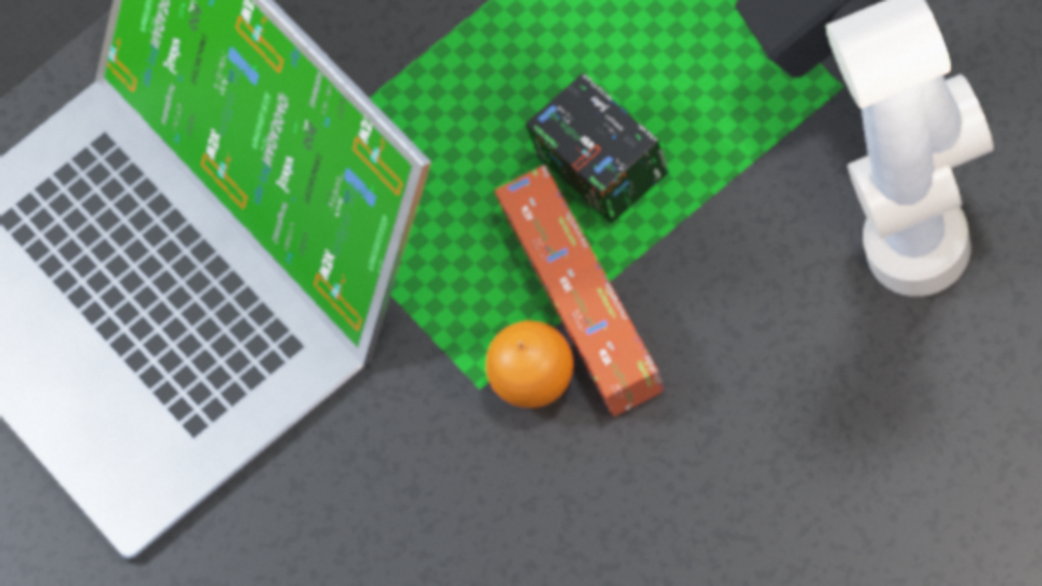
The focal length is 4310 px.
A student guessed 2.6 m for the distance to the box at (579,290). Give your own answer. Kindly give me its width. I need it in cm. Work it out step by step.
Distance ≈ 326.1 cm
Edge pixels: (553, 304), (604, 277)
Size in pixels = √((604 - 553)² + (304 - 277)²) = 58 px
True size = distance × size in pixels / focal length = 326.1 × 58 / 4310 = 4.4 cm
